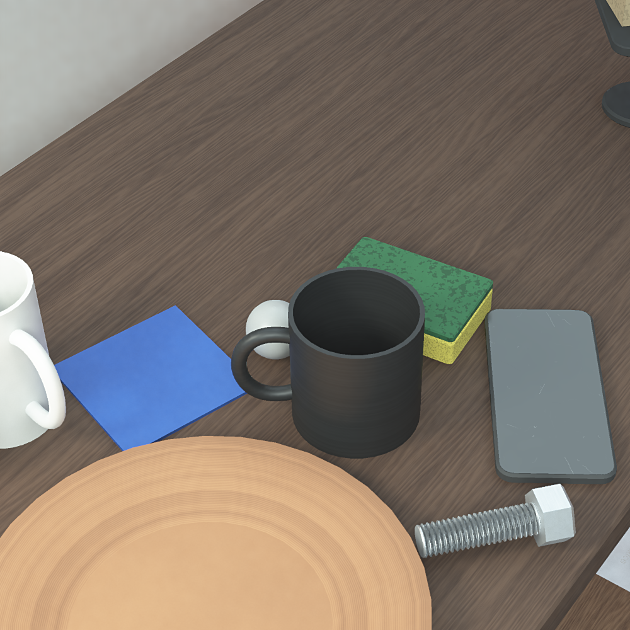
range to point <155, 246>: 102 cm.
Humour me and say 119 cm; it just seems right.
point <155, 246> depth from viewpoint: 102 cm.
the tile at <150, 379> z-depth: 91 cm.
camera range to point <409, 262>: 96 cm.
